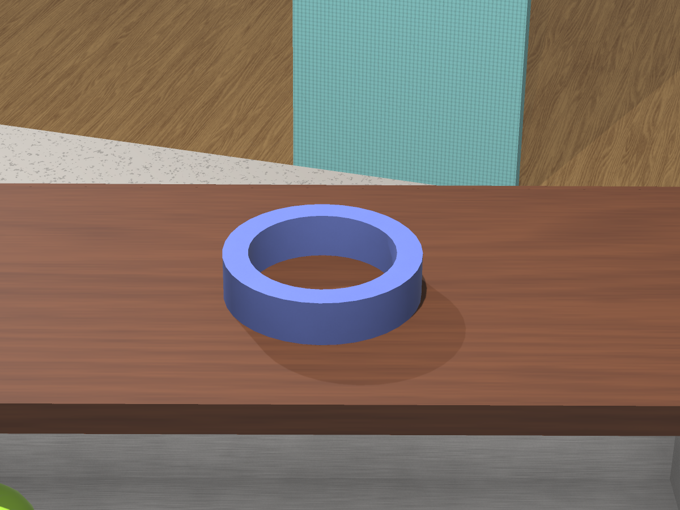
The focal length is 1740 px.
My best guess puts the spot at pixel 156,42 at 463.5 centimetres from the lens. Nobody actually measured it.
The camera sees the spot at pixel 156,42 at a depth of 427.3 centimetres.
